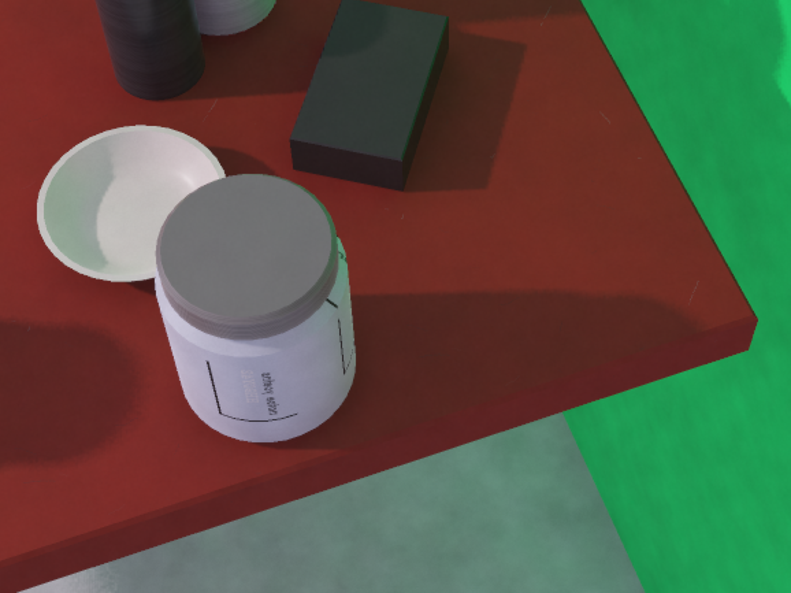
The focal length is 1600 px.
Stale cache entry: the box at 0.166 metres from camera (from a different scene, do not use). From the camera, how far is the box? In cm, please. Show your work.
True span ~ 5.4 cm
Edge pixels: (314, 75), (427, 111)
Span in pixels = sqrt((427 - 314)**2 + (111 - 75)**2) = 119 px
Depth = focal length * true span / span in pixels = 1600 * 5.4 / 119 = 72.6 cm
